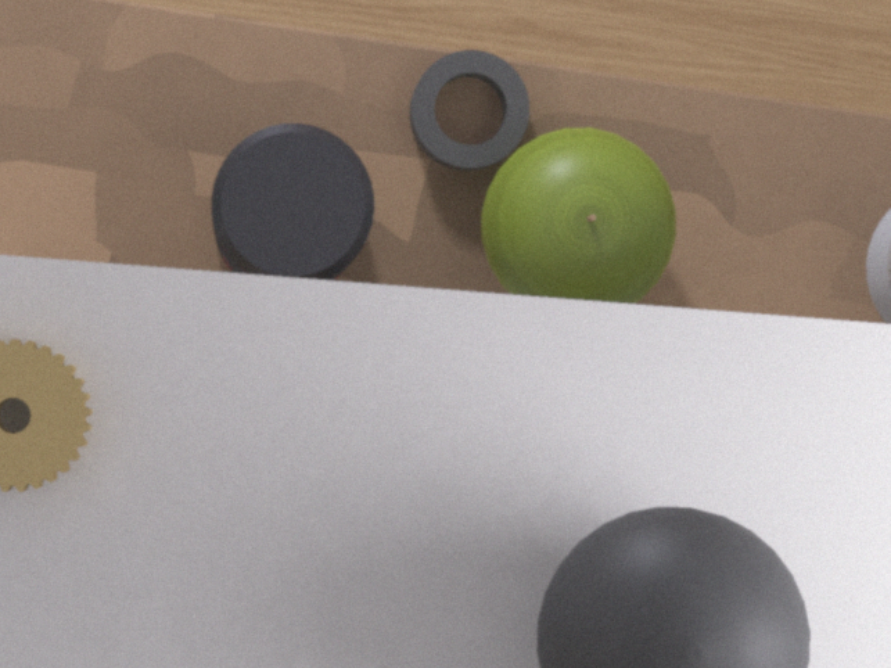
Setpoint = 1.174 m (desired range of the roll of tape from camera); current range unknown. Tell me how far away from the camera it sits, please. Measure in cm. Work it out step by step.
True size ≈ 5.4 cm
Endpoints: (426, 153), (512, 67)
Size in the image = √((512 - 426)² + (153 - 67)²) = 122 px
Focal length ≈ 2720 px
Depth = focal length × true size / size in the image = 2720 × 5.4 / 122 = 120.4 cm
